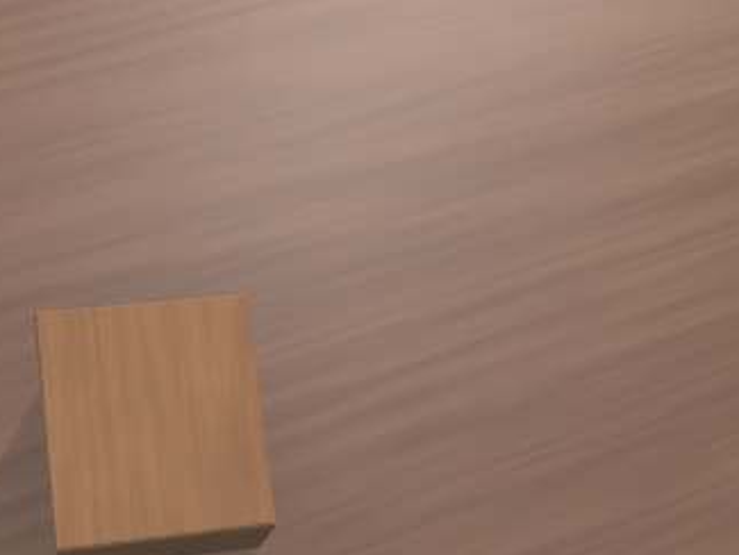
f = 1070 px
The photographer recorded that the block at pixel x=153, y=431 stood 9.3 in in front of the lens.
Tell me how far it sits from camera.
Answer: 9.3 in
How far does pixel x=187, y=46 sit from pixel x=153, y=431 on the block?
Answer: 5.2 in
